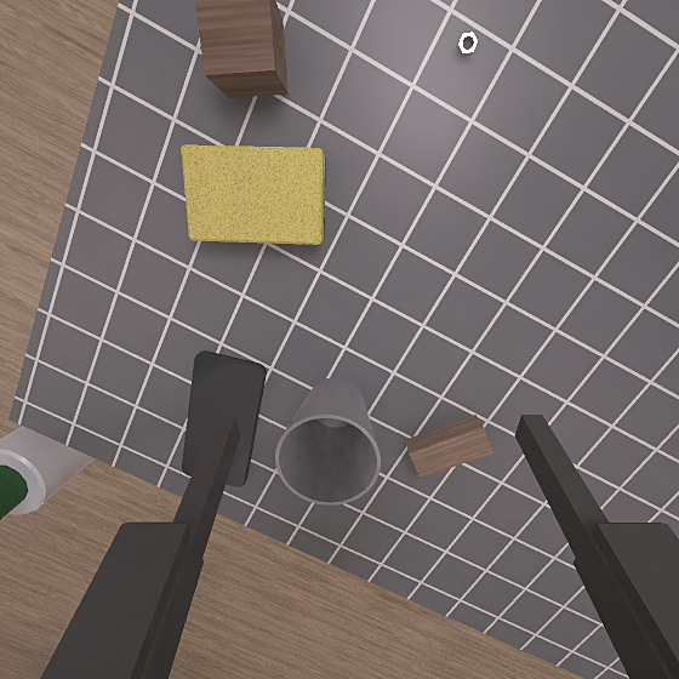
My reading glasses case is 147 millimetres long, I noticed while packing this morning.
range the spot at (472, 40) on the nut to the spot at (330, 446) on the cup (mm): 363
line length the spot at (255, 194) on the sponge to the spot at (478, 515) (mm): 409
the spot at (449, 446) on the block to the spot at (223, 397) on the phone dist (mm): 234
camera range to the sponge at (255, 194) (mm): 303
